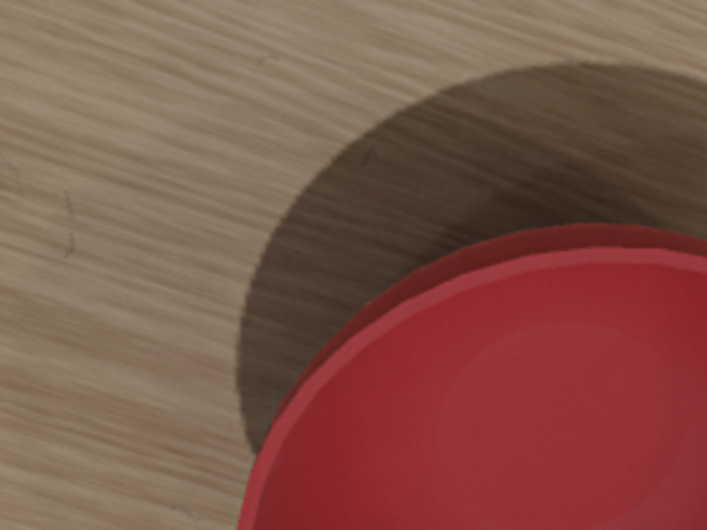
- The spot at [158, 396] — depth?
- Roughly 39.2 centimeters.
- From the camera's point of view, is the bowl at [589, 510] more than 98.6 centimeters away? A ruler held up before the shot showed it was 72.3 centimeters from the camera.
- no
